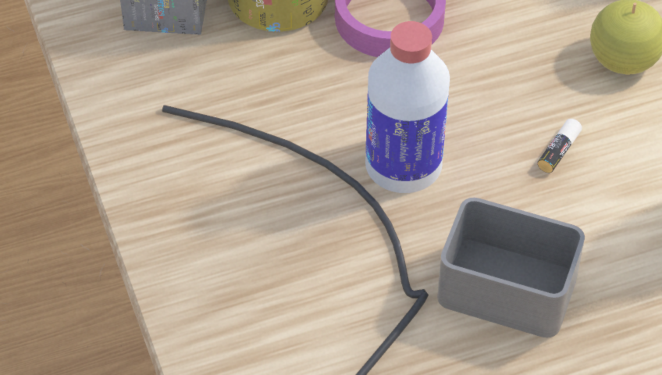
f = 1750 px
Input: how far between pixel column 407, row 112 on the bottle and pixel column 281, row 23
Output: roughly 0.21 metres
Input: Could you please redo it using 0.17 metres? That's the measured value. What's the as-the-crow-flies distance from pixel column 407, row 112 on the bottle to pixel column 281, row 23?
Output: 0.17 metres
